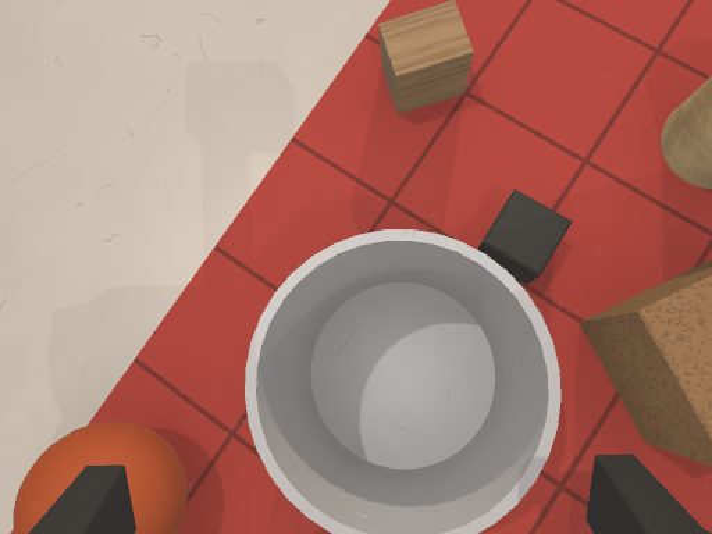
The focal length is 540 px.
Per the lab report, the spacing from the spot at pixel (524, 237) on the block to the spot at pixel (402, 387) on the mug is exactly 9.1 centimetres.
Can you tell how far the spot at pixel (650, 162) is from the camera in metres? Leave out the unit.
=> 0.273
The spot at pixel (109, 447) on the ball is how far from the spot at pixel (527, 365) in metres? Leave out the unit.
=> 0.168
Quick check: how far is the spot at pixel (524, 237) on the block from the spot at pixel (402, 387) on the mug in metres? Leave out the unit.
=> 0.091
